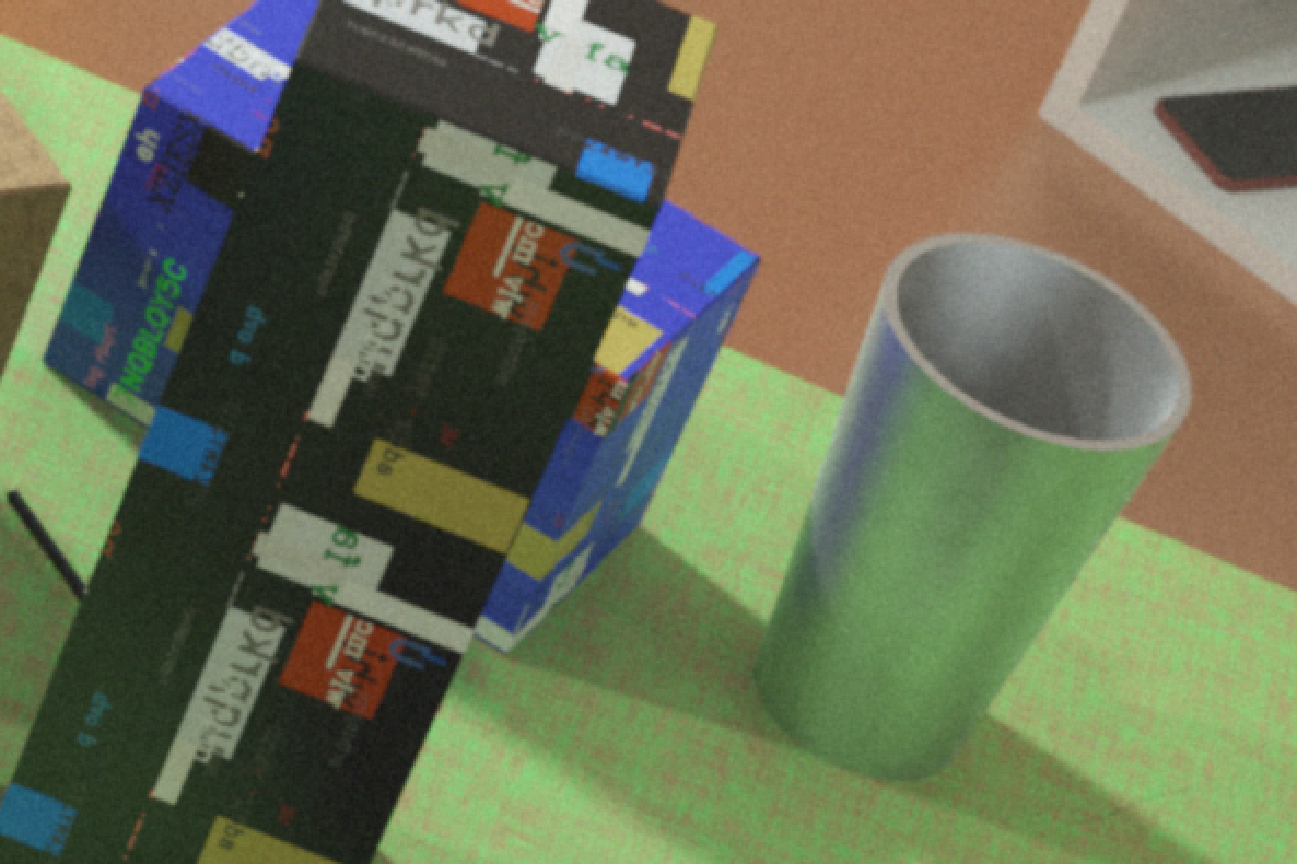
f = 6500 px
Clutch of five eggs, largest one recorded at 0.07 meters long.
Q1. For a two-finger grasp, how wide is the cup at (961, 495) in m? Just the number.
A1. 0.06

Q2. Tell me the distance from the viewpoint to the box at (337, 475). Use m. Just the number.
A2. 1.23

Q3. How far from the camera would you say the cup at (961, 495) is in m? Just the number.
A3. 1.38

